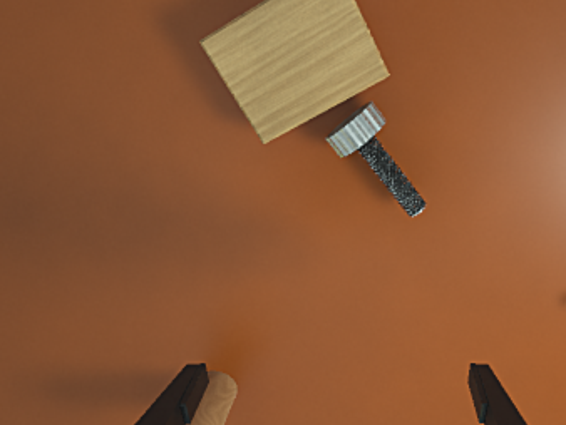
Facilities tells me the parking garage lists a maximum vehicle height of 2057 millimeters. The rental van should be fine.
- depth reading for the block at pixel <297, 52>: 162 millimeters
